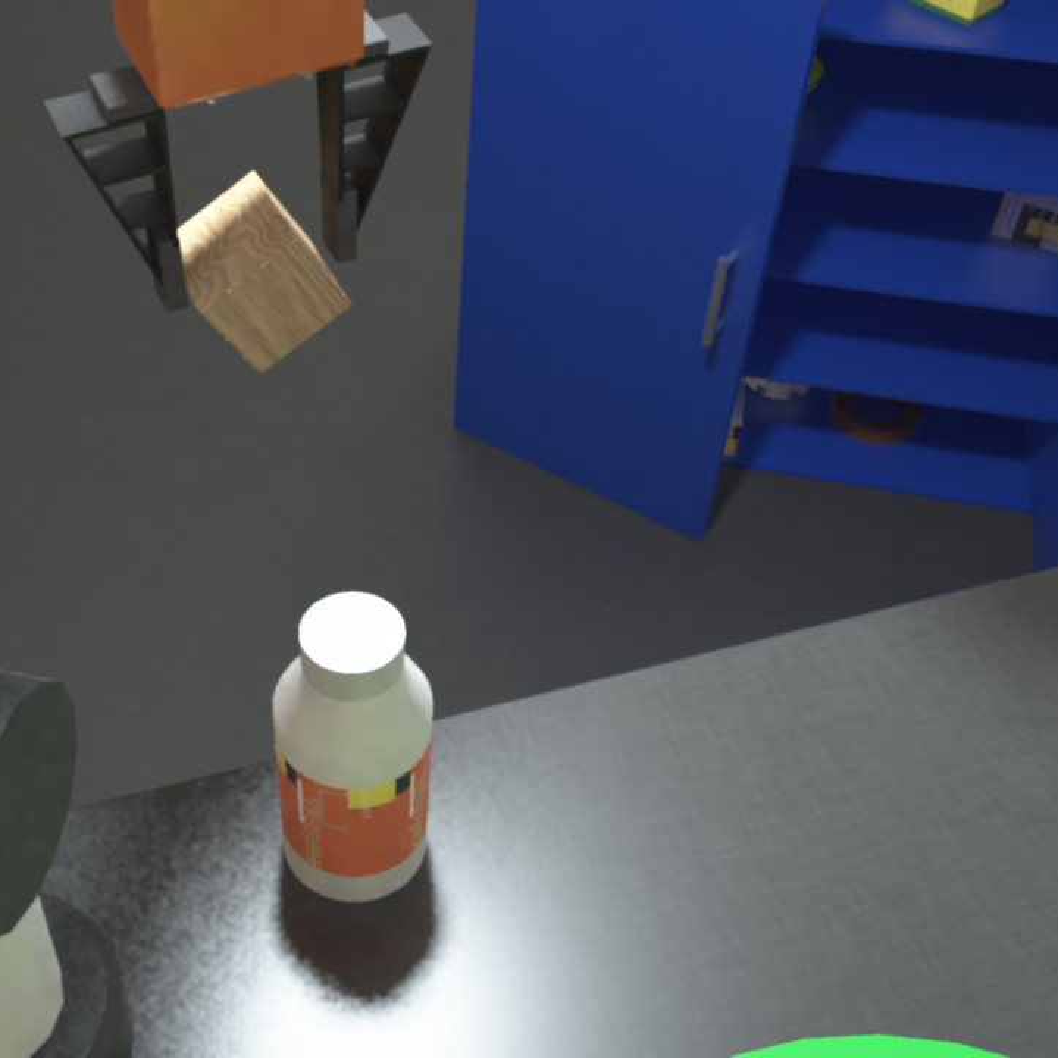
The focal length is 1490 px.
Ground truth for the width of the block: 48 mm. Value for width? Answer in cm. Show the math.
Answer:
Physical span: about 4.8 cm, as given
There's nothing to calculate: the width is 4.8 cm.
